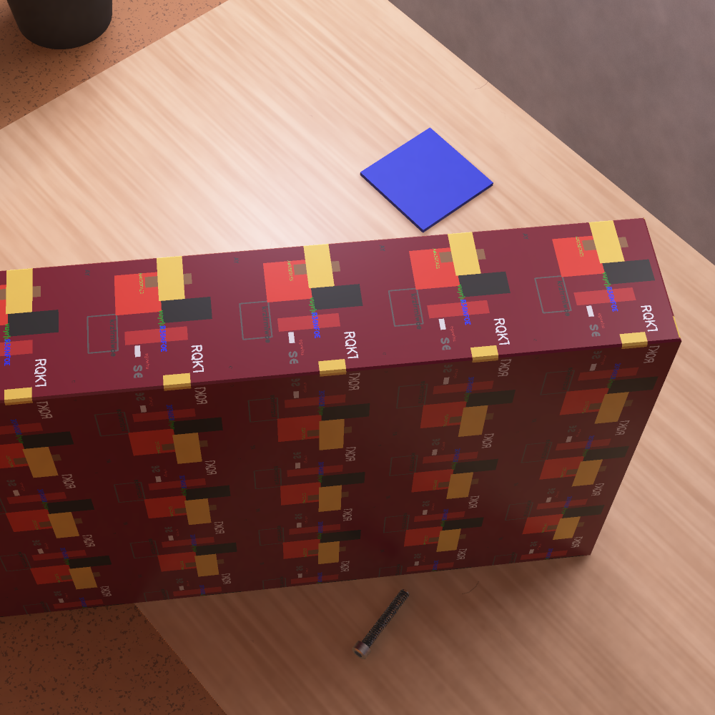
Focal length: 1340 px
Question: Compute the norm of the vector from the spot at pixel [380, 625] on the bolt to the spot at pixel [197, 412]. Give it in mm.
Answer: 178 millimetres

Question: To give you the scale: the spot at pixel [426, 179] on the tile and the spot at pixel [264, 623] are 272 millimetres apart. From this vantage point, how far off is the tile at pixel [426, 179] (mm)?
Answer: 746 millimetres

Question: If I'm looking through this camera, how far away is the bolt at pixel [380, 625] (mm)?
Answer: 603 millimetres

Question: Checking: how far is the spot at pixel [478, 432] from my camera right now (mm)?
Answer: 512 millimetres

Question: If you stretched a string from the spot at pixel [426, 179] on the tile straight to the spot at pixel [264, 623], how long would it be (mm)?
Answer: 272 millimetres

